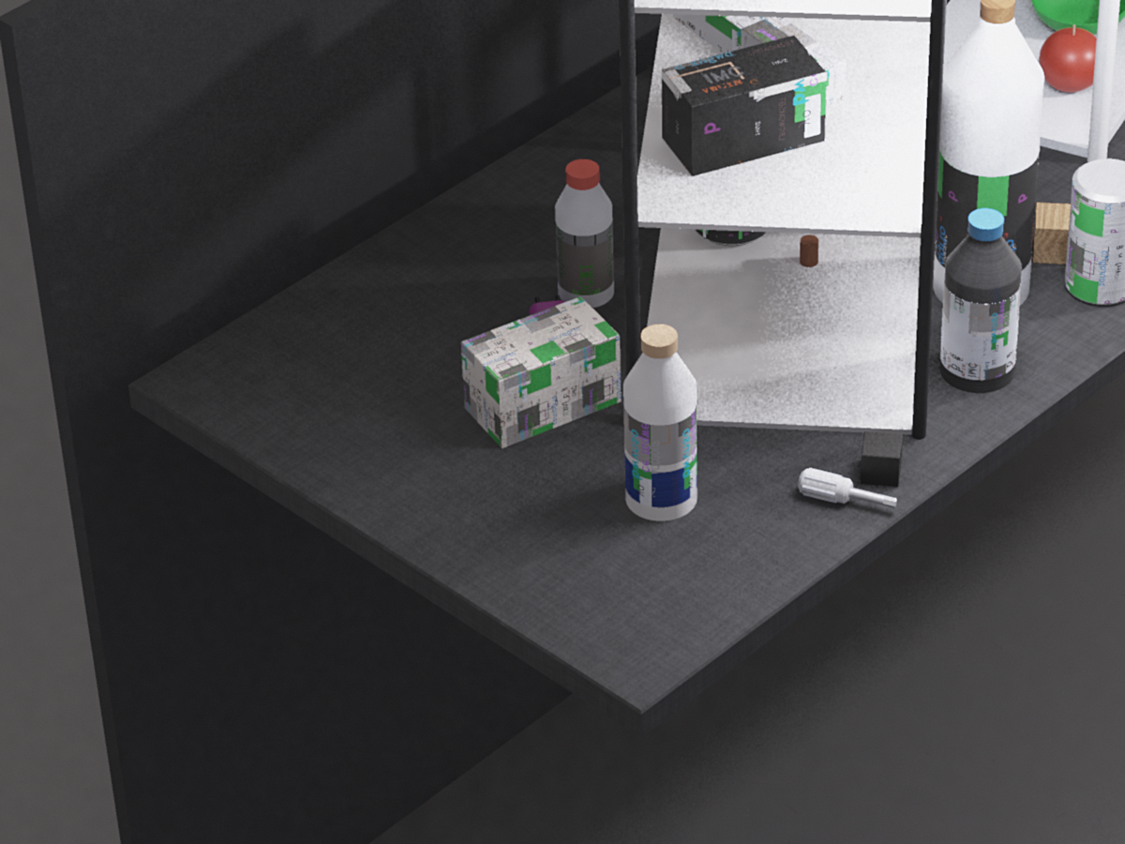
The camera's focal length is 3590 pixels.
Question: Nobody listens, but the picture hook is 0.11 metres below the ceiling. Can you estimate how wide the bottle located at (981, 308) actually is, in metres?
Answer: 0.07 metres

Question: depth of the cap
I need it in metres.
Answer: 3.31 metres

